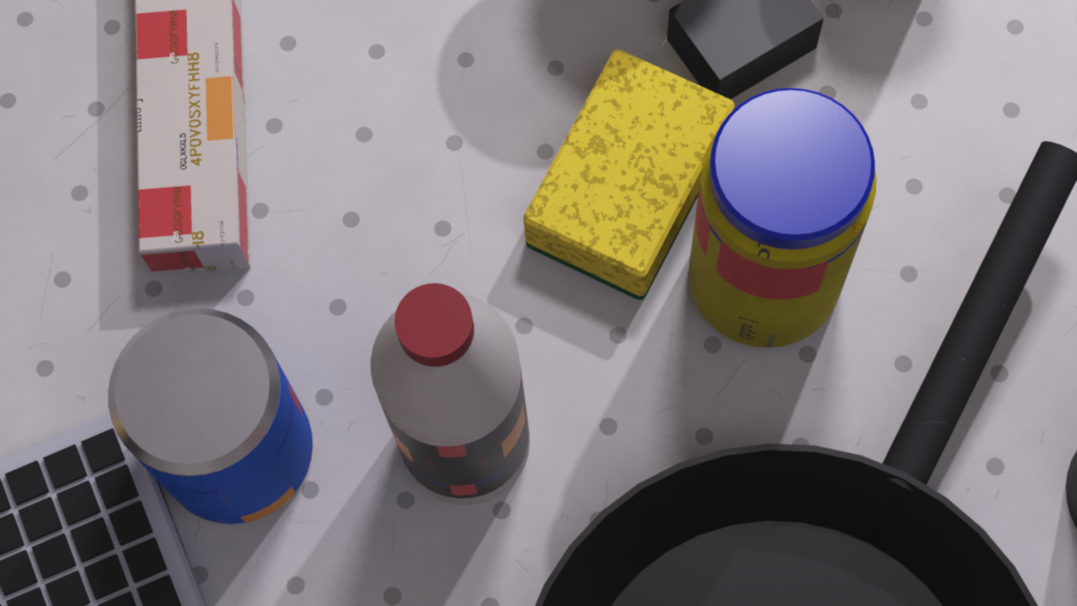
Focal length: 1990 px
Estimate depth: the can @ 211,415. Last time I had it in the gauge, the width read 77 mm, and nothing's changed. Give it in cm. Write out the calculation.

Real size = 7.7 cm (from the question)
Edges: (151, 474), (275, 357)
Size in the image = √((275 − 151)² + (474 − 357)²) = 170 px
Distance = focal length × real size / size in the image = 1990 × 7.7 / 170 = 90.1 cm
